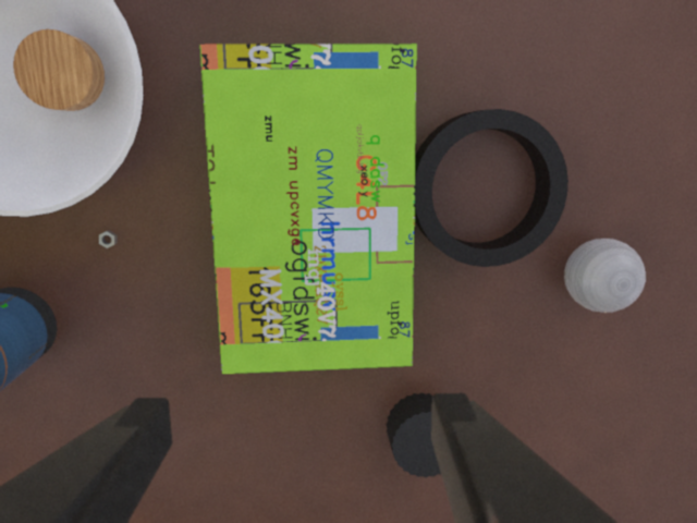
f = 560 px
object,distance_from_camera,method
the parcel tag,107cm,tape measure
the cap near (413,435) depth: 38cm
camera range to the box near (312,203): 34cm
